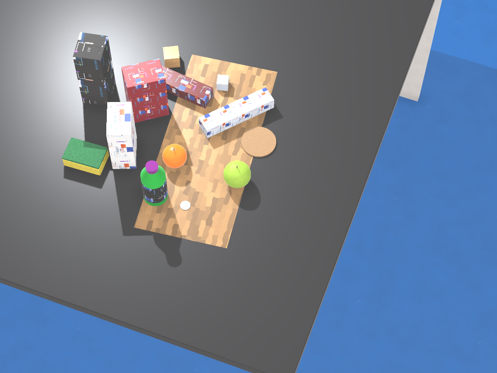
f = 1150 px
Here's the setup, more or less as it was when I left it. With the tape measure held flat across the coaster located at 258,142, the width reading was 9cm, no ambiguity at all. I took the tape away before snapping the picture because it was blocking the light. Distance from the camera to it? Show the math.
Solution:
Actual size = 9.0 cm (your figure)
Opposite edges: (241, 142), (275, 142)
Apparent size = 275 - 241 = 34 px
Depth = focal length · actual size / apparent size = 1150 · 9.0 / 34 = 304.4 cm
